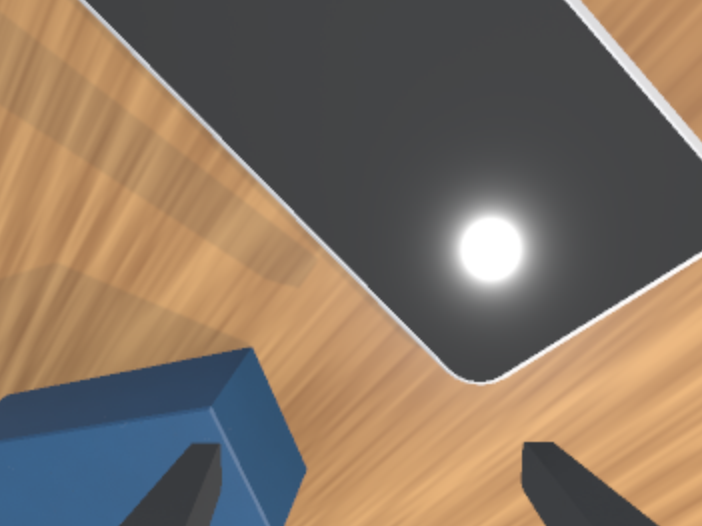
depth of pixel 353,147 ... 13.5 cm
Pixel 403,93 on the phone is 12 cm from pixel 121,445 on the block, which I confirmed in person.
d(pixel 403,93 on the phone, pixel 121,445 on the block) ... 12 cm
